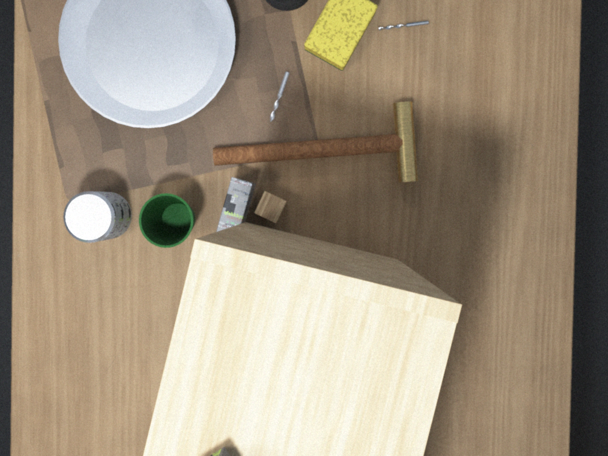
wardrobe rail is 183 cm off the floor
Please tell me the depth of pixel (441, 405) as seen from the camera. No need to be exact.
133 cm or so.
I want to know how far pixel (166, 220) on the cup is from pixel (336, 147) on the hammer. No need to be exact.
Around 26 cm, point to point.
